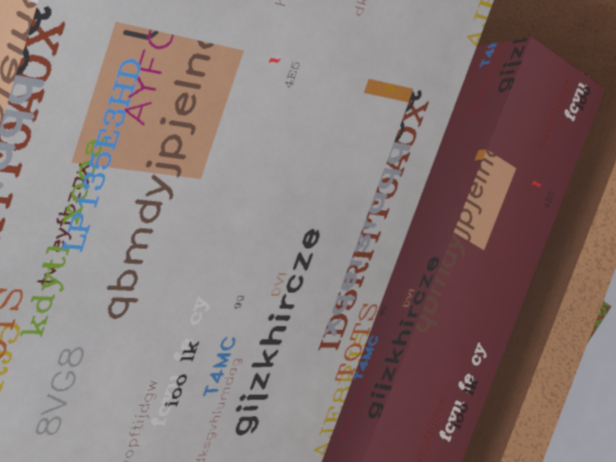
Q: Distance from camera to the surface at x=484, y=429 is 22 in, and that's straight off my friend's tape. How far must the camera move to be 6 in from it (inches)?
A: 16
